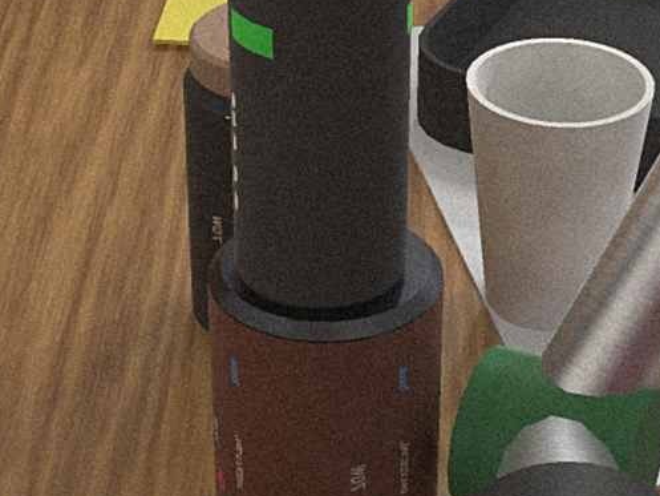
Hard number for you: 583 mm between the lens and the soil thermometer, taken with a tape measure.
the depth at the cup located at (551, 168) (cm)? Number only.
78.3
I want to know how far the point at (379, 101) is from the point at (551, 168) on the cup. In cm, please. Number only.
18.1
